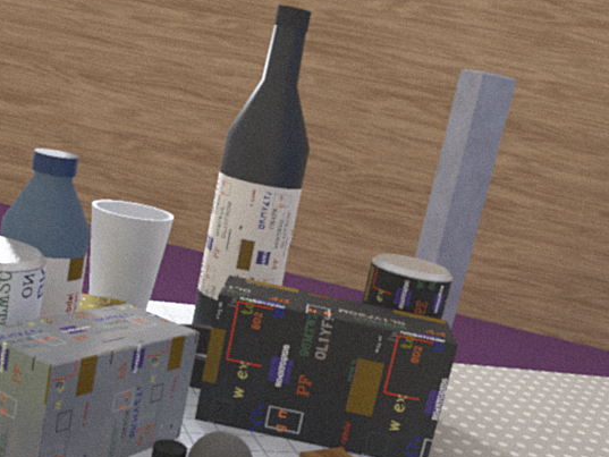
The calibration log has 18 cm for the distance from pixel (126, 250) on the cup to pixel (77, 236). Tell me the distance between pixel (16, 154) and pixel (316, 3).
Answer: 155 cm
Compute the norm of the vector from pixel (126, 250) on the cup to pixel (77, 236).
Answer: 18 cm
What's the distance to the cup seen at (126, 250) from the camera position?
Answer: 77.5 cm
